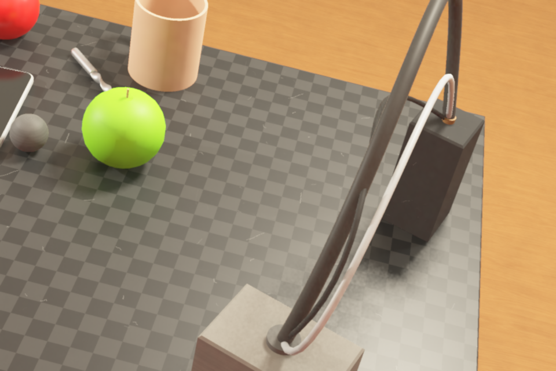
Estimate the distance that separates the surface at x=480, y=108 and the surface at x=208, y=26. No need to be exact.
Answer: 0.68 m
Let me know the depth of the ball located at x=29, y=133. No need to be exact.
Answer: 1.01 m
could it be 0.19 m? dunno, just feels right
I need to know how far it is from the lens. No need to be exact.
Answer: 1.01 m
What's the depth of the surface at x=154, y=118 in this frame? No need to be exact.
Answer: 1.01 m
